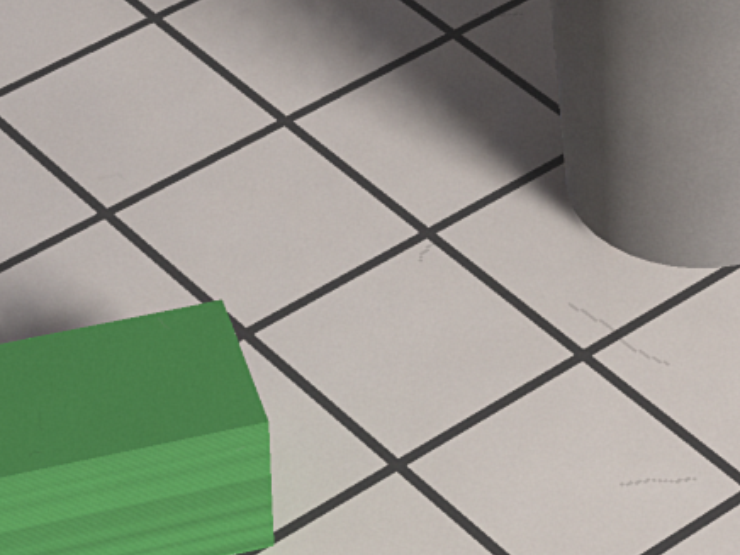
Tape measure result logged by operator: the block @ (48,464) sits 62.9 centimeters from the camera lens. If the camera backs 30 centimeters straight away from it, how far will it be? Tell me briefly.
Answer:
That would be 92.9 centimeters.
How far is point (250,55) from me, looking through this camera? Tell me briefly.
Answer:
That's 79.1 centimeters.
